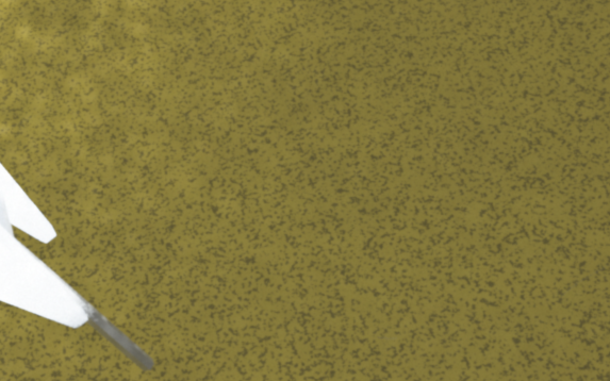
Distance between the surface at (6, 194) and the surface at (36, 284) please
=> Approximately 3.9 centimeters
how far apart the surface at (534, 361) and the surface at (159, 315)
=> Approximately 13.8 centimeters
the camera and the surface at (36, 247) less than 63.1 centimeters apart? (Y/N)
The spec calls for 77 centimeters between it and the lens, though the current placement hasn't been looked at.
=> Y
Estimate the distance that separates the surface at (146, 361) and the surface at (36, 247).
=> Approximately 16.6 centimeters
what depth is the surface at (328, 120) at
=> Approximately 53.5 centimeters
